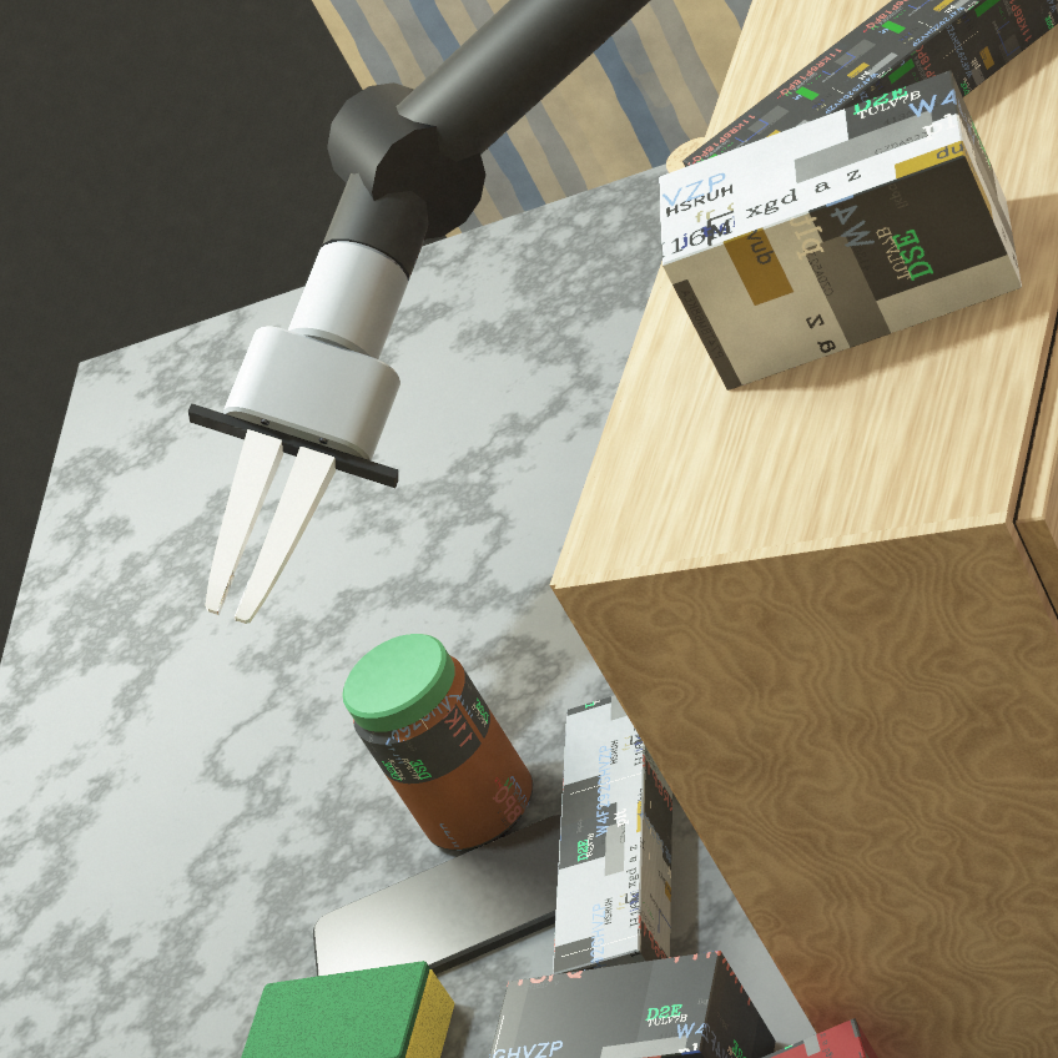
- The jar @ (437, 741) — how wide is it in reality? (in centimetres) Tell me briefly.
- The span of the jar @ (437, 741) from edge to edge is 7 centimeters.
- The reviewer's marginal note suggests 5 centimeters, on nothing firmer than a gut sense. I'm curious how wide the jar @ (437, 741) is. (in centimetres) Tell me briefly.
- The jar @ (437, 741) measures 7 centimeters across.
